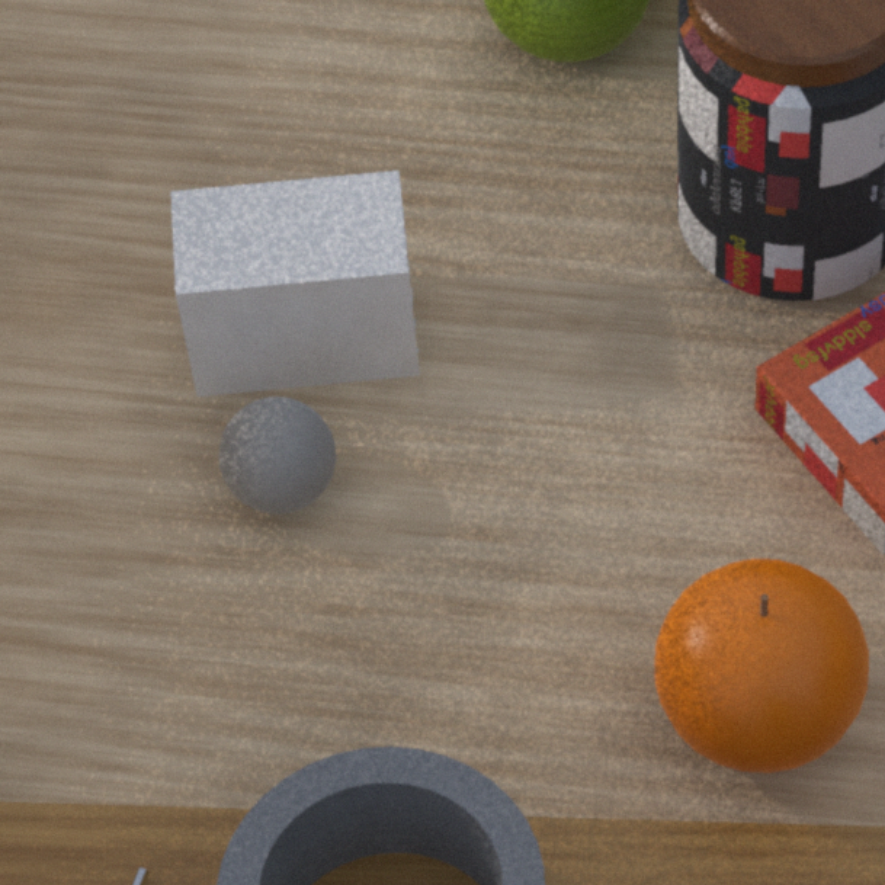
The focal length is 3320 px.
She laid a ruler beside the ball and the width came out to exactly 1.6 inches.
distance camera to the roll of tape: 43.1 inches
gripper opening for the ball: 1.6 inches
